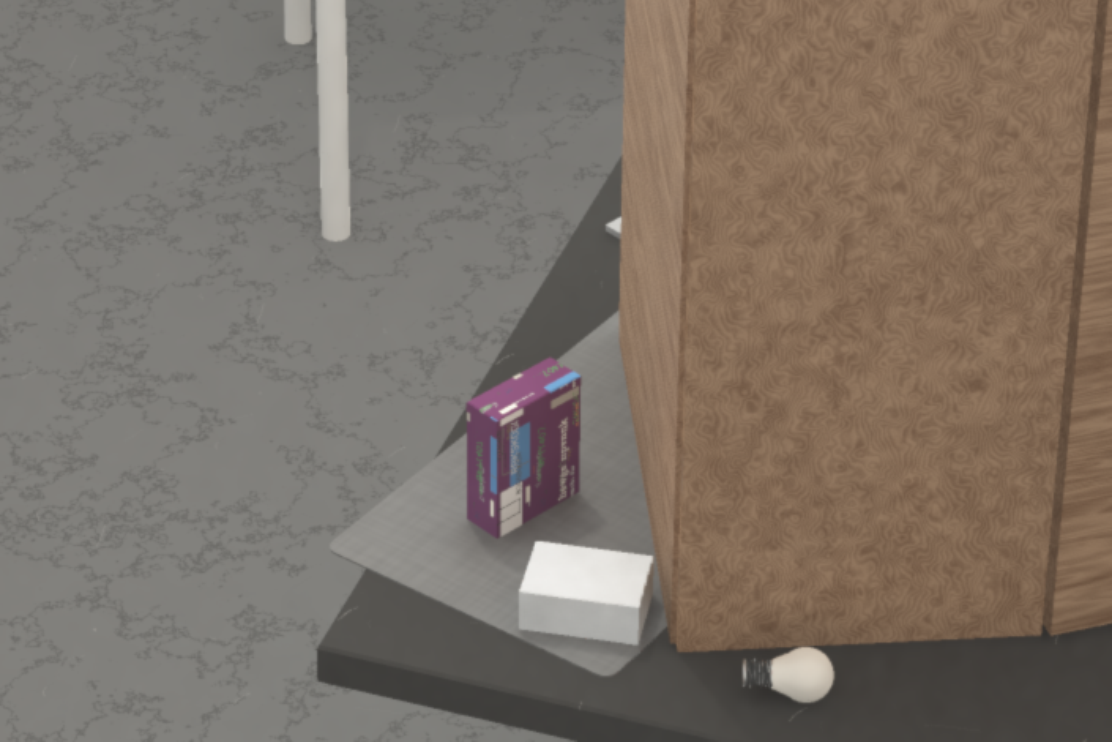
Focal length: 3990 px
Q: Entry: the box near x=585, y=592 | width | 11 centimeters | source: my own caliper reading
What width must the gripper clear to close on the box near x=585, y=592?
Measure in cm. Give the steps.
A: Physical size ≈ 11.0 cm, as given
Answer: 11.0 cm
